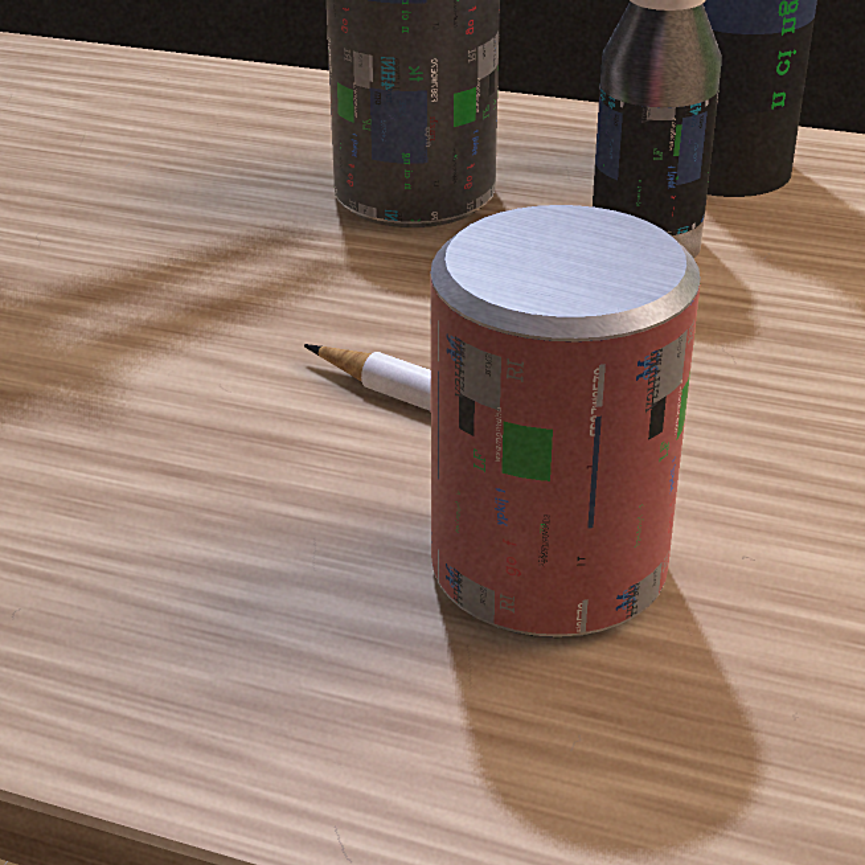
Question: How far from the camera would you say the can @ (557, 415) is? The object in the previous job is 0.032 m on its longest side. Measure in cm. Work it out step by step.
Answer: True span ≈ 12.6 cm
Edge pixels: (565, 205), (565, 636)
Span in the image = 636 - 205 = 431 px
Focal length ≈ 1550 px
Depth = focal length * true span / span in the image = 1550 * 12.6 / 431 = 45.3 cm
